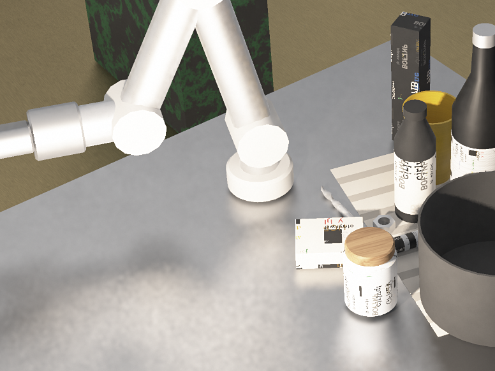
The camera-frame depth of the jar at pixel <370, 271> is 5.6 feet.
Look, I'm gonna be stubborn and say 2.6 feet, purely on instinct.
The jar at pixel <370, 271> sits 5.6 feet from the camera.
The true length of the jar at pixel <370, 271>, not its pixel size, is 0.4 feet.
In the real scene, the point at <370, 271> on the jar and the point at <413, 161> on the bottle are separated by 0.6 feet, point to point.
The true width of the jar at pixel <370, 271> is 0.2 feet.
